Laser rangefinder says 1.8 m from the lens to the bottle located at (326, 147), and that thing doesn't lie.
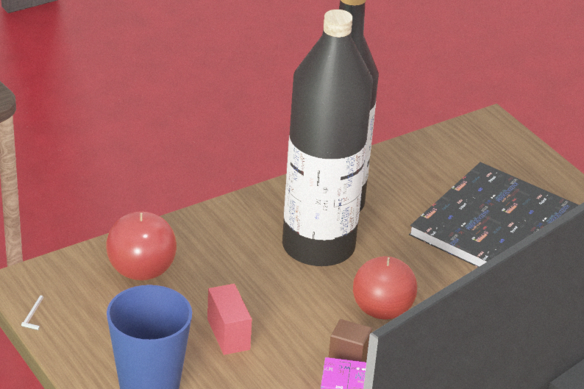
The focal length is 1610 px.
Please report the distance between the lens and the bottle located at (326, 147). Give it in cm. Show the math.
Depth ≈ 180.0 cm (your figure)
Answer: 180.0 cm
